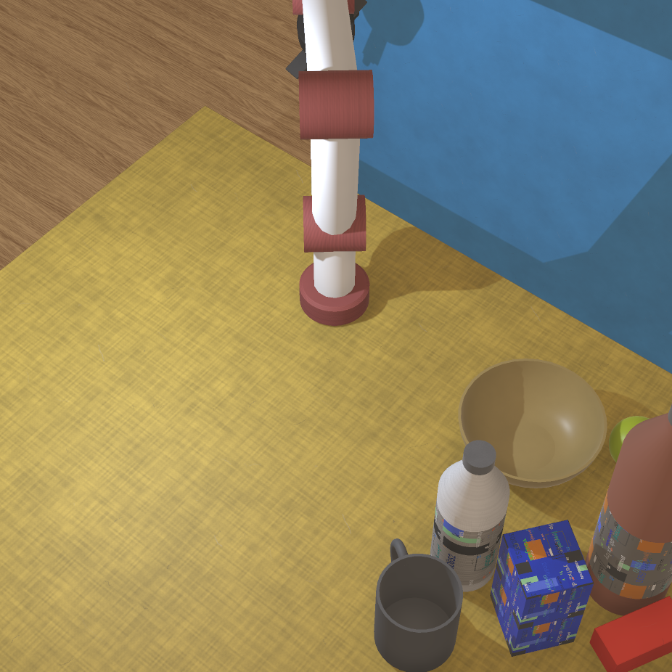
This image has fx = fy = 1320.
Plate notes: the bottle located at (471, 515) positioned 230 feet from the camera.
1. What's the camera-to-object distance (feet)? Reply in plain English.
Roughly 4.1 feet. The 230 feet figure must have the wrong number or unit.
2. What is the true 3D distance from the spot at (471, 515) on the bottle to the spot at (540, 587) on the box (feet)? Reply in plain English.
Around 0.3 feet.
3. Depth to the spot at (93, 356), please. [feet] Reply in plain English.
I'd say 5 feet.
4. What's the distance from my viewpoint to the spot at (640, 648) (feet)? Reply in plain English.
About 4.2 feet.
